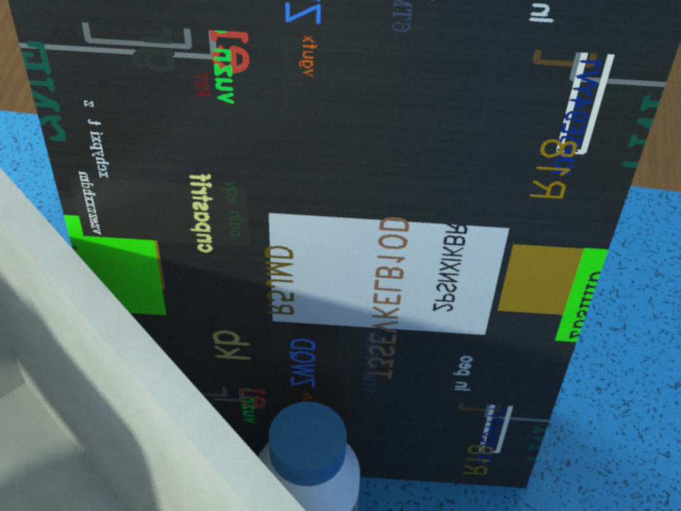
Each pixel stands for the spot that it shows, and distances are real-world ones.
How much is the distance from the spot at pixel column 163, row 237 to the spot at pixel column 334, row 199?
0.066 meters
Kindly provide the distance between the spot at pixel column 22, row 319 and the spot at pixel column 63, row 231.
0.157 meters
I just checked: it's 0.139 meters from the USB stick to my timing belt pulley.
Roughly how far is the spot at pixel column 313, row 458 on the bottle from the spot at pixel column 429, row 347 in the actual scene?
0.063 meters
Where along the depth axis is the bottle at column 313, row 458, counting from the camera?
0.416 meters
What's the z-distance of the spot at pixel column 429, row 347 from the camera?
0.434 meters
